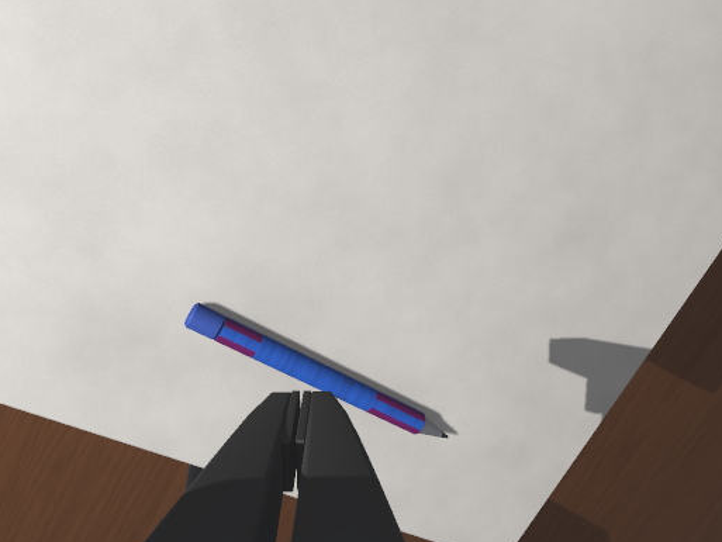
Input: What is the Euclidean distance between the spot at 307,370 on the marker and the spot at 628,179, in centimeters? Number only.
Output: 16.8
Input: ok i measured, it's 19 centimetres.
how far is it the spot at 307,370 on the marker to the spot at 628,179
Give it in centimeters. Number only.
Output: 19
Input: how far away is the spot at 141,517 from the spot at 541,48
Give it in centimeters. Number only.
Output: 141.5
